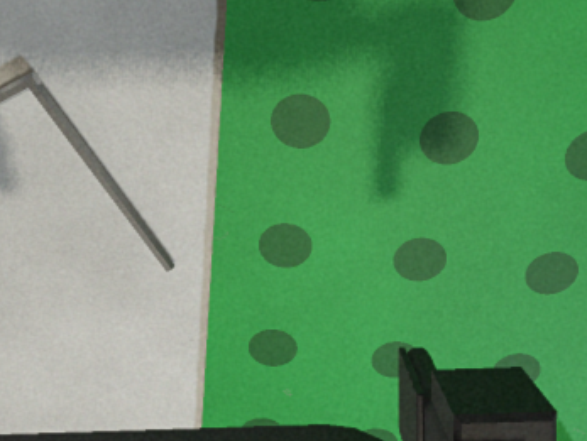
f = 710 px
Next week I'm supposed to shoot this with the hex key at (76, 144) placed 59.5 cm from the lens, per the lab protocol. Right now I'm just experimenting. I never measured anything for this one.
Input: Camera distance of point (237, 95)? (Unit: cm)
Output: 17.2
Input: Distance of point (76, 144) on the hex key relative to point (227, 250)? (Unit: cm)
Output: 4.8
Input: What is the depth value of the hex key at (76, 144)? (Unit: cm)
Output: 18
